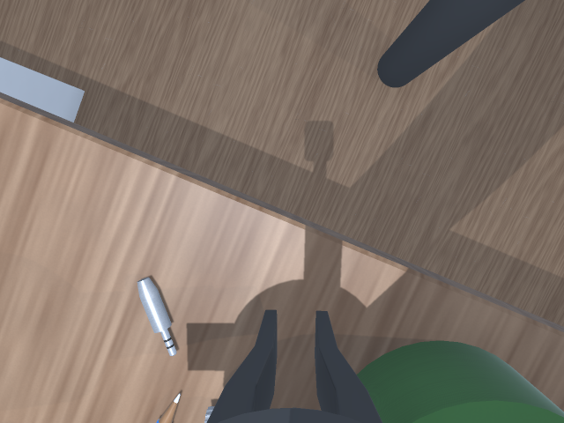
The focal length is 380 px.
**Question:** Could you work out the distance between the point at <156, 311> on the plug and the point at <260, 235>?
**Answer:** 5.9 centimetres

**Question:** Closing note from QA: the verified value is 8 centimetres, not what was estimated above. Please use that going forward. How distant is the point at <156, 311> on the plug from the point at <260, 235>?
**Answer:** 8 centimetres

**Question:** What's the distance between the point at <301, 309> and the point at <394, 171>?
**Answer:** 108.6 centimetres

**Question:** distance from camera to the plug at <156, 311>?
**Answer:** 23.4 centimetres

